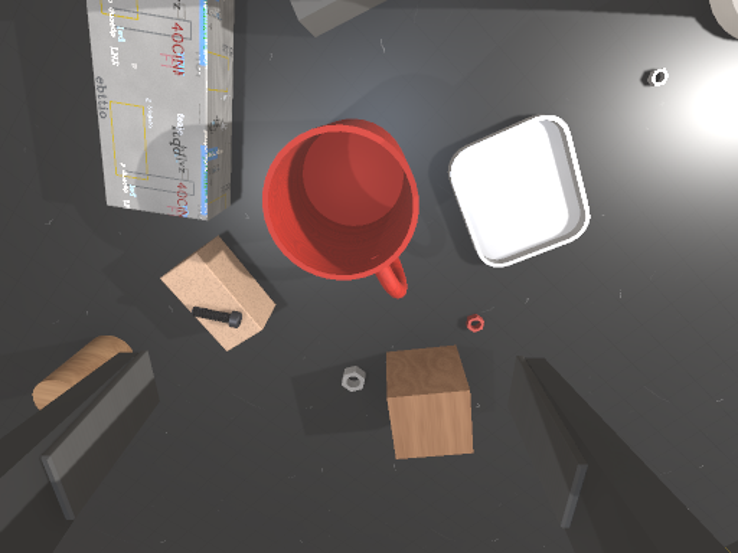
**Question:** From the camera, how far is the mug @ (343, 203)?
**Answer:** roughly 31 centimetres

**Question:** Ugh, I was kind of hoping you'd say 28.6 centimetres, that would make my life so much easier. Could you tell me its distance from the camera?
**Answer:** roughly 31 centimetres

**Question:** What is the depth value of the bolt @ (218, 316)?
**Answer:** roughly 29.4 centimetres

